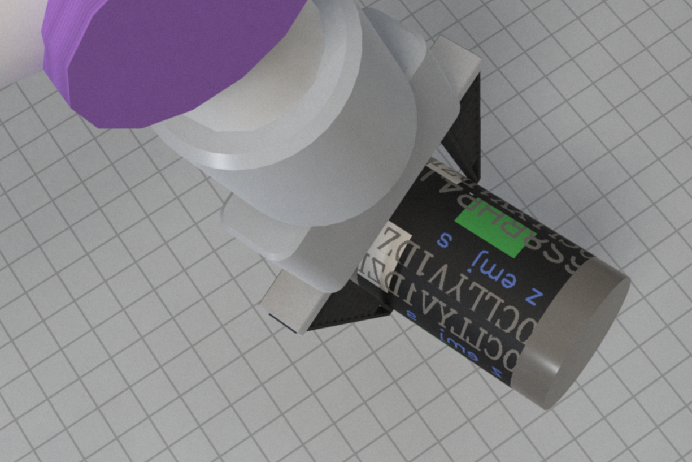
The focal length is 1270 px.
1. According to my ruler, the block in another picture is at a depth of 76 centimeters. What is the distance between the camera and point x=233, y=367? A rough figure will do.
68 centimeters
